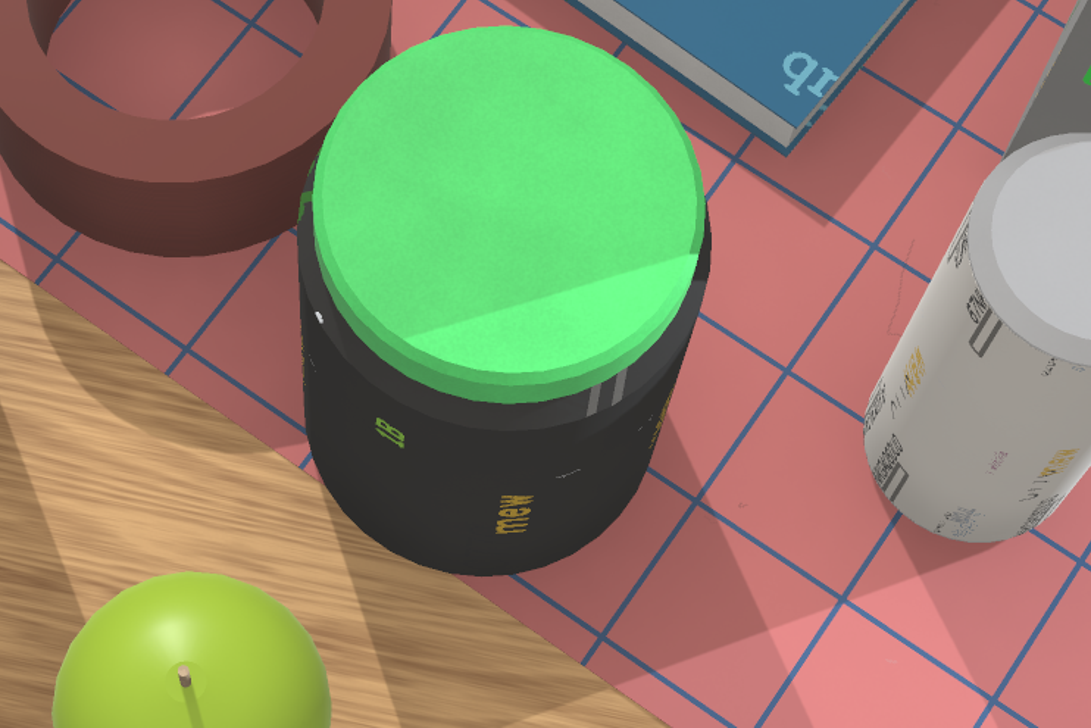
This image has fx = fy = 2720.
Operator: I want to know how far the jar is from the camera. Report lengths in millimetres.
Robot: 557 millimeters
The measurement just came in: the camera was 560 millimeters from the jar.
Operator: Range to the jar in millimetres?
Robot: 560 millimeters
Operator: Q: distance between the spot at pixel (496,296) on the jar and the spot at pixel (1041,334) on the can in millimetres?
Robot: 113 millimeters
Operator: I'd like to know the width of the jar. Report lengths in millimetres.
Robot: 85 millimeters
